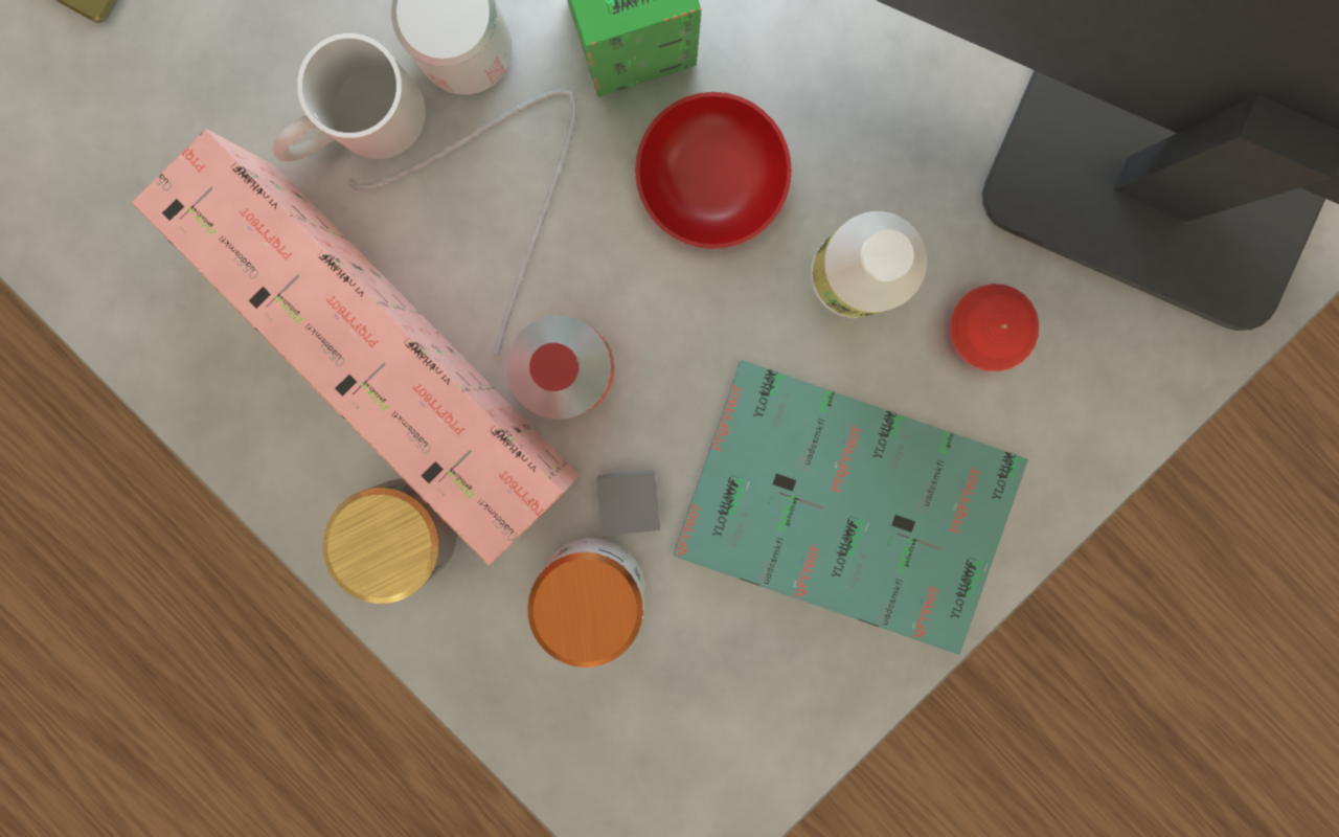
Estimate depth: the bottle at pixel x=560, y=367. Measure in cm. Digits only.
108.7
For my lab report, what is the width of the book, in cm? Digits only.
14.2
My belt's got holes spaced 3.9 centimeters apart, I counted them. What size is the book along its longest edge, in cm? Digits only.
20.9
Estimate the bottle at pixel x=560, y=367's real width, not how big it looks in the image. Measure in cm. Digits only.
6.8
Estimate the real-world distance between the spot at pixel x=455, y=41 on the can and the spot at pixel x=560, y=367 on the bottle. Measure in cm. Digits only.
21.6
